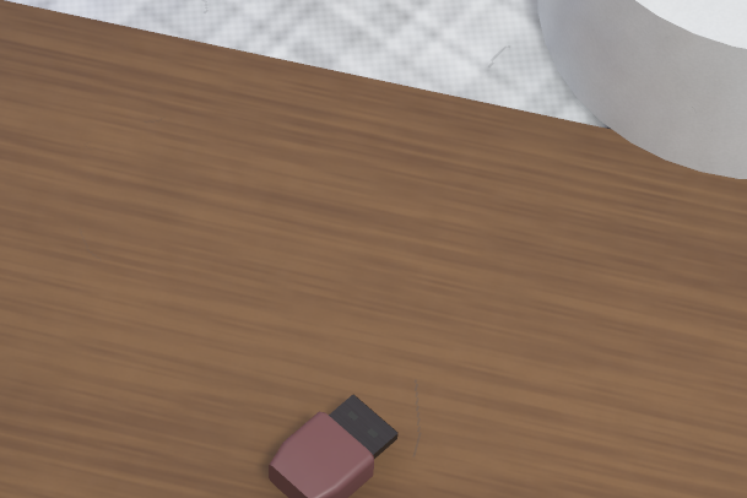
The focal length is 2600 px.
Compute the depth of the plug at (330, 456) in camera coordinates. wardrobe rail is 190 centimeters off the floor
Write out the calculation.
Real size ≈ 1.8 cm
Opposite edges: (303, 425), (362, 484)
Size in the image = sqrt((362 - 303)^2 + (484 - 425)^2) = 83 px
Distance from the camera = focal length * real size / size in the image = 2600 * 1.8 / 83 = 56.4 cm
